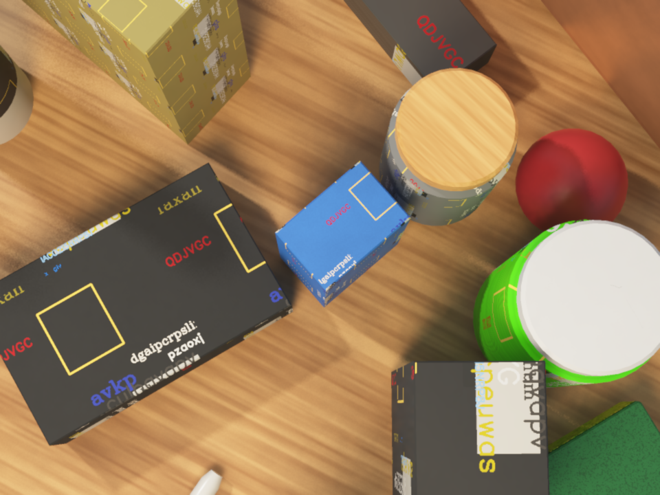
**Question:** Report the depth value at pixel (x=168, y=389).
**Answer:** Roughly 26.7 inches

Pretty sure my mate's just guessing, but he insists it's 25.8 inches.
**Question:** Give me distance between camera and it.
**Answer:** Roughly 26.7 inches

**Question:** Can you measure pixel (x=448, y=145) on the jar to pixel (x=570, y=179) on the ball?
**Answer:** Roughly 3.6 inches

